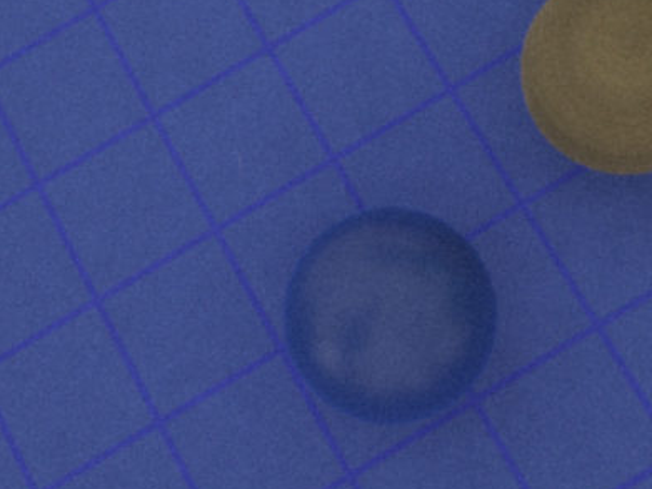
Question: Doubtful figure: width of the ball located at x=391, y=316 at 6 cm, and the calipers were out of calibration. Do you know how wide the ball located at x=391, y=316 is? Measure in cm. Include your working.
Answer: Depth ≈ 38.1 cm
Edge pixels: (284, 316), (497, 316)
Size in pixels = 497 - 284 = 213 px
Focal length ≈ 1490 px
Physical size = depth · size in pixels / focal length = 38.1 · 213 / 1490 = 5.4 cm
